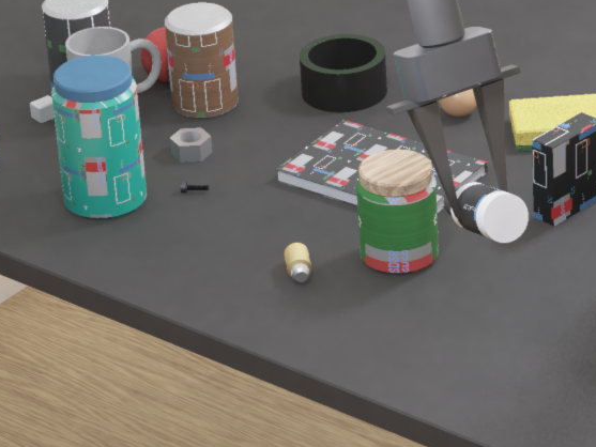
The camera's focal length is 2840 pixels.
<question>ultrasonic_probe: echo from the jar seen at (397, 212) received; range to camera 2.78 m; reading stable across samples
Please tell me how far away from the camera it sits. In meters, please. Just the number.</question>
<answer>2.78</answer>
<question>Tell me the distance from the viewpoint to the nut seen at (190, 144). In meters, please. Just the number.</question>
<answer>3.03</answer>
